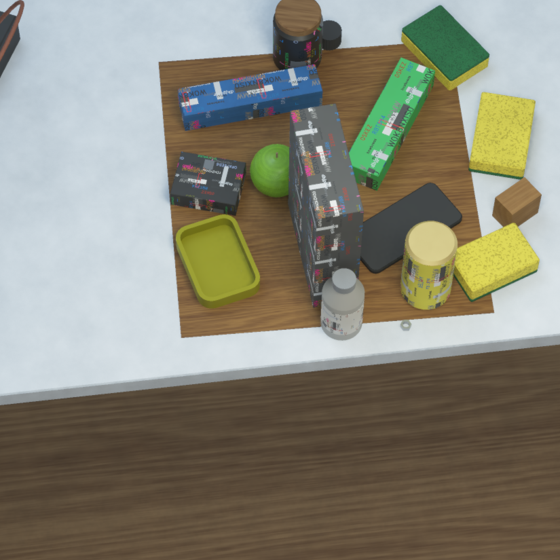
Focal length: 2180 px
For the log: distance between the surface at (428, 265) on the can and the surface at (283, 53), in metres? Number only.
0.42
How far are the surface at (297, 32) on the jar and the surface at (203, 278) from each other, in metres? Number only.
0.36
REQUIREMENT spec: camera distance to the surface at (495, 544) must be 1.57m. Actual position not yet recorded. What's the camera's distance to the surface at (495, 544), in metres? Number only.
3.52
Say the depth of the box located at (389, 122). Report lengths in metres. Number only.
2.94
